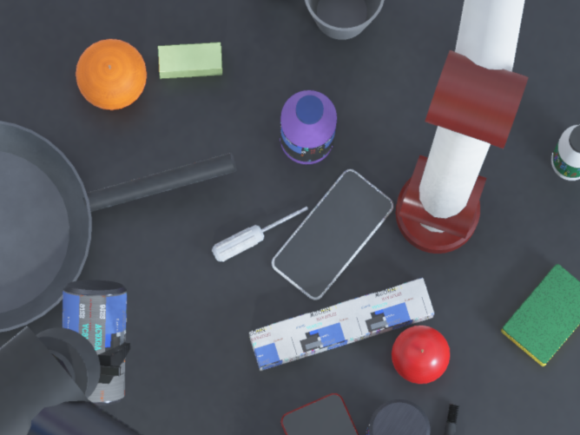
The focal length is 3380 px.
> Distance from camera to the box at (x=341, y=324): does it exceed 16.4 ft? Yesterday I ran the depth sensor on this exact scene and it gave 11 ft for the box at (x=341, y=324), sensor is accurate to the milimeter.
no
